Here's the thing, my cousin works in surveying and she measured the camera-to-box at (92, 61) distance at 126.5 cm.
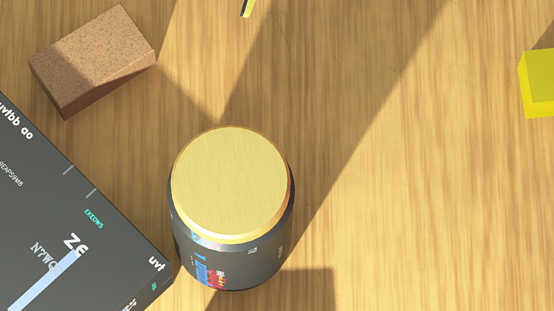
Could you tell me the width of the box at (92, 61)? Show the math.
Distance ≈ 126.5 cm (from the question)
Opposite edges: (73, 30), (111, 91)
Size in the image = √((111 − 73)² + (91 − 30)²) = 72 px
Focal length ≈ 1830 px
Physical size = distance × size in the image ÷ focal length = 126.5 × 72 ÷ 1830 = 5.0 cm
